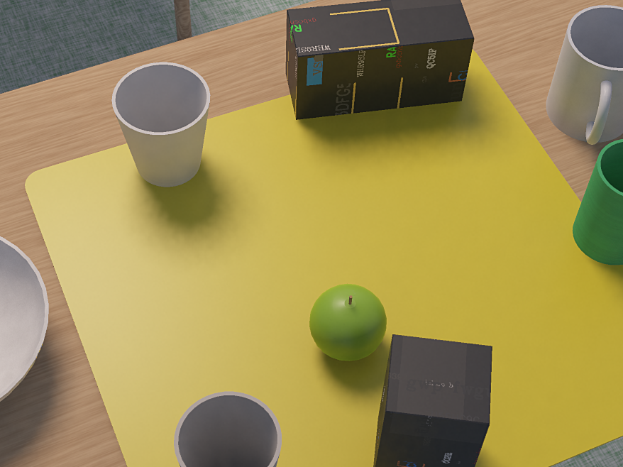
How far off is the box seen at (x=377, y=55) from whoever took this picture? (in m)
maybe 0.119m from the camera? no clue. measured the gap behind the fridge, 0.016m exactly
1.062m
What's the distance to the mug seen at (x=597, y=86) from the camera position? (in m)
1.054m
